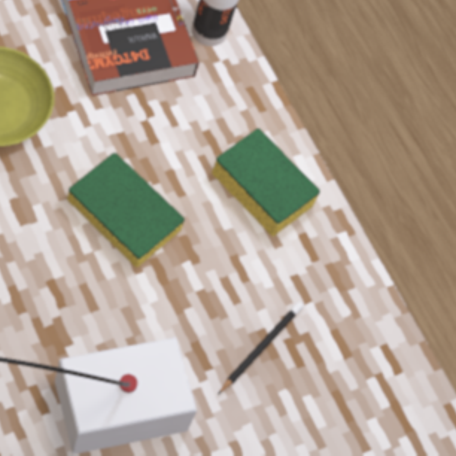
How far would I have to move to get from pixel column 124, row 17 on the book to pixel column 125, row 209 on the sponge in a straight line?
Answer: Straight line: 0.26 m.
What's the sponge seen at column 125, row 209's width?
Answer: roughly 0.08 m
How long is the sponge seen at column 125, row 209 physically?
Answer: 0.12 m or so.
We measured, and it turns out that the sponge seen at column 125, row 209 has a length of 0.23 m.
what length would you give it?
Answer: 0.23 m end to end.
